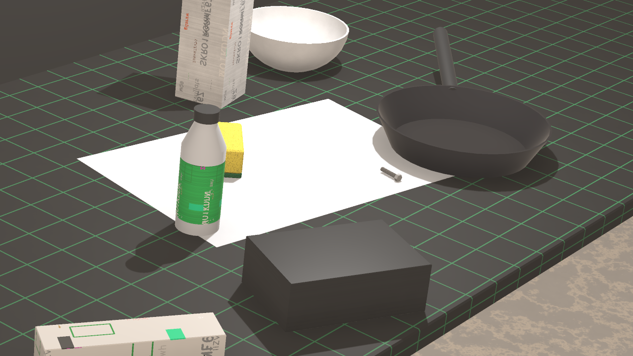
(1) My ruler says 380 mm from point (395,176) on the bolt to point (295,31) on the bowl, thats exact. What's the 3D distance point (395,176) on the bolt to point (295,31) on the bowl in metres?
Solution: Straight line: 0.38 metres.
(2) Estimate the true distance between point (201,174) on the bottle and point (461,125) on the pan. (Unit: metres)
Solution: Straight line: 0.43 metres.
